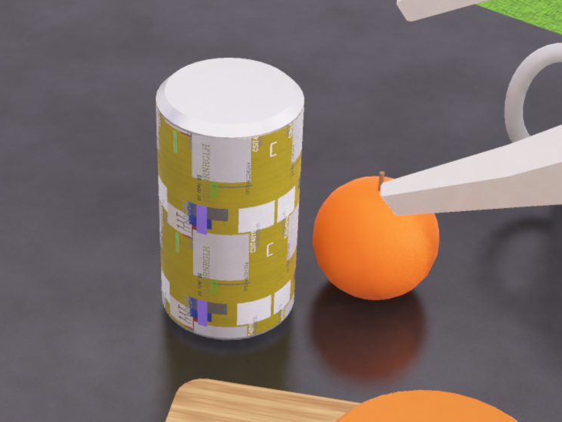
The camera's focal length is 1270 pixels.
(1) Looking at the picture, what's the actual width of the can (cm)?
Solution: Approx. 6.4 cm.
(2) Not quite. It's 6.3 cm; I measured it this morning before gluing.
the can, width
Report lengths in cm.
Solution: 6.3 cm.
